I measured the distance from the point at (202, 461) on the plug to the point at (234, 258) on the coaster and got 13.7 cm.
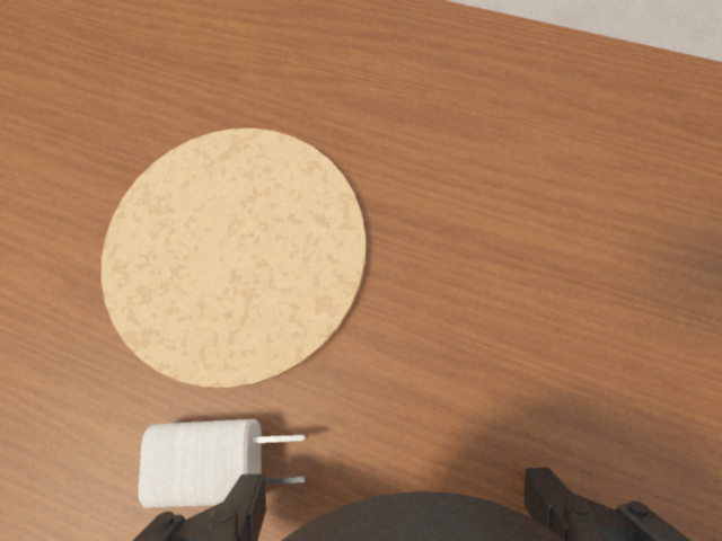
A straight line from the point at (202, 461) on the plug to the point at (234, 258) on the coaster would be 13.7 cm long.
